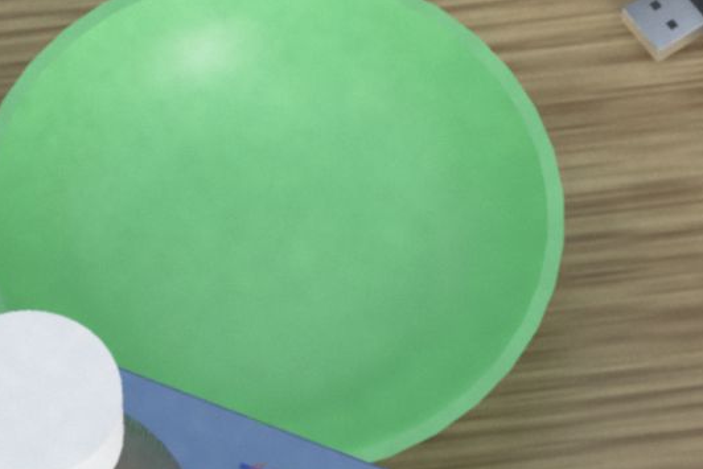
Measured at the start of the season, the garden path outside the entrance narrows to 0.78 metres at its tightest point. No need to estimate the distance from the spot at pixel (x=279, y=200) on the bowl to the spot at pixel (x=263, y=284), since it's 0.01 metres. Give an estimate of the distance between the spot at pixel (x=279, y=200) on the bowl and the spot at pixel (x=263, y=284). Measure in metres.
0.01 metres.
